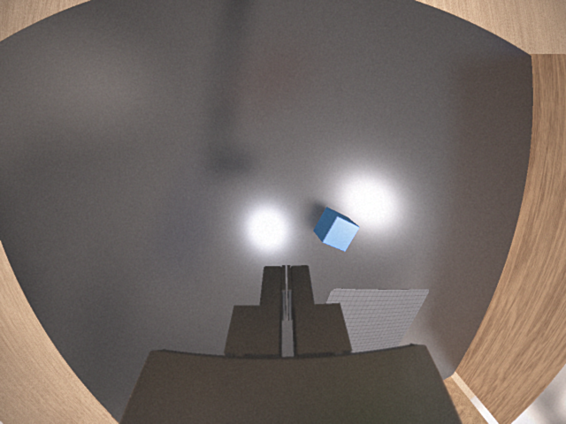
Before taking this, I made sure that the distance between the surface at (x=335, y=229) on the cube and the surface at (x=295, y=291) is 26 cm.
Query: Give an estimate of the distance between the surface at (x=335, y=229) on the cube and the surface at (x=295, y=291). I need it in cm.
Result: 26
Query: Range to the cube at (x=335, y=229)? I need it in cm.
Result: 42.6
